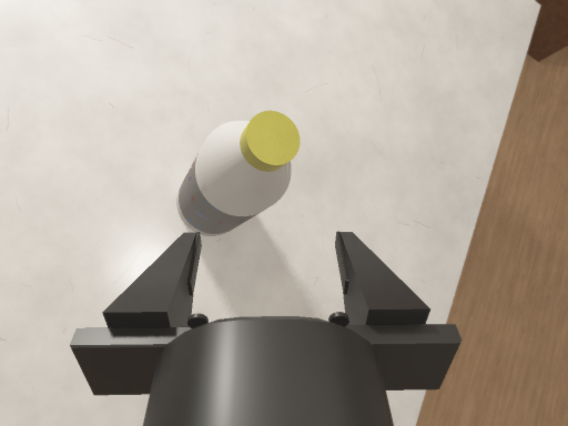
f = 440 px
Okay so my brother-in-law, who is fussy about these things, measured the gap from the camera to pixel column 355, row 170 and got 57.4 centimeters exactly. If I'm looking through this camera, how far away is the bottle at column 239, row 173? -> 31.9 centimeters.
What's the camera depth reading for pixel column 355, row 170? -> 57.4 centimeters.
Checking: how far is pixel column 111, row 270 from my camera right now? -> 45 centimeters.
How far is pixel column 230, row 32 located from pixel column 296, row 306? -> 34.7 centimeters.
